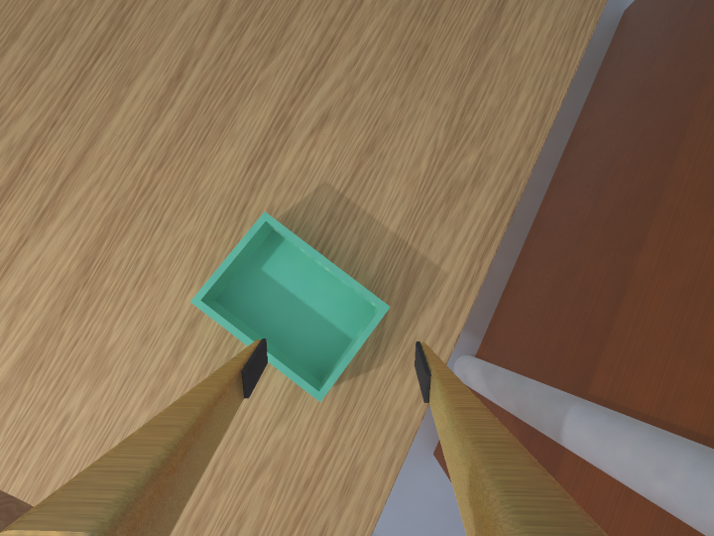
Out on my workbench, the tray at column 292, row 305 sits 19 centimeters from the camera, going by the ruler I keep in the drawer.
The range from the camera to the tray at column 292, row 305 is 19 centimeters.
